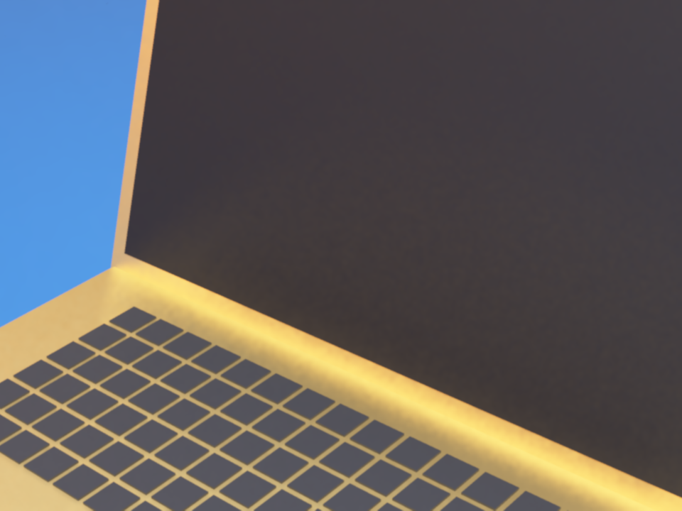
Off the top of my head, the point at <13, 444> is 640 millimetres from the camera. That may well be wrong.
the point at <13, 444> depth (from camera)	574 millimetres.
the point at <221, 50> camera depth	641 millimetres.
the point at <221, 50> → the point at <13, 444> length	204 millimetres.
